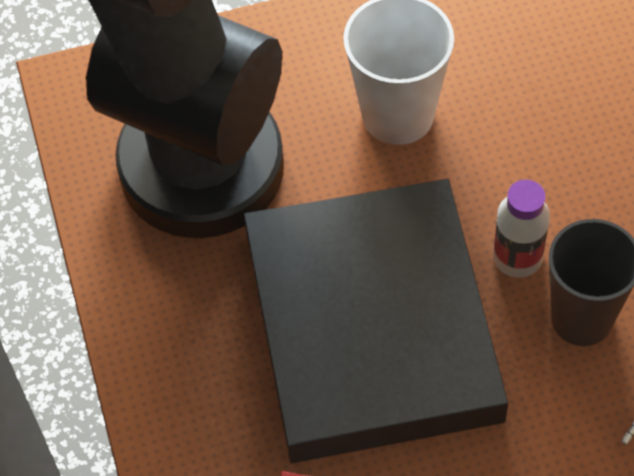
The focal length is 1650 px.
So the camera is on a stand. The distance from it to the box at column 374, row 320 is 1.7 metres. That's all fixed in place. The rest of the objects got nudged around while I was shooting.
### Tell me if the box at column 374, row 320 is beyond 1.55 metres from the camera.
yes

